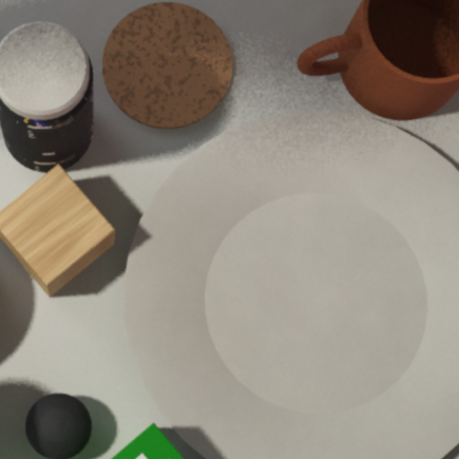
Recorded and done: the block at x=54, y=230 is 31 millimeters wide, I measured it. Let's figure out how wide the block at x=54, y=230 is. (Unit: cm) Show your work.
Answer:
Actual span = 3.1 cm (given)
There's nothing to calculate: the width is 3.1 cm.
